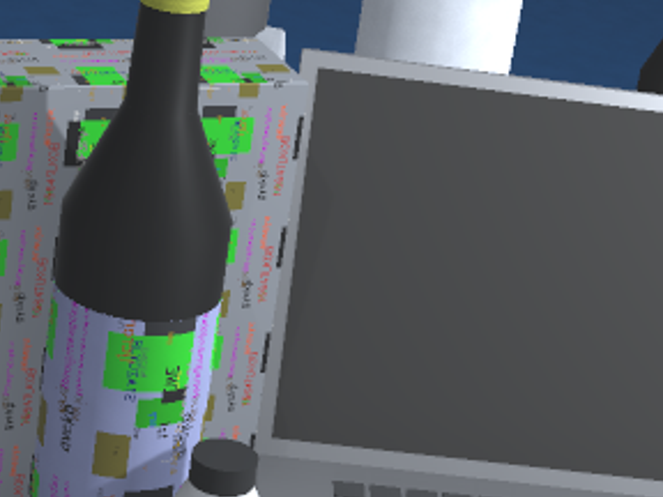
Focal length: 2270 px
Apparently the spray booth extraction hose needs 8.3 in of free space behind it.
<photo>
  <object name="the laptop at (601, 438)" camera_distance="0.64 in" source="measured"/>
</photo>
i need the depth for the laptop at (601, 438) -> It looks closer to 47.2 in, so I'd double-check that 0.64 in.
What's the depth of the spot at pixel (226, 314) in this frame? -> 44.2 in
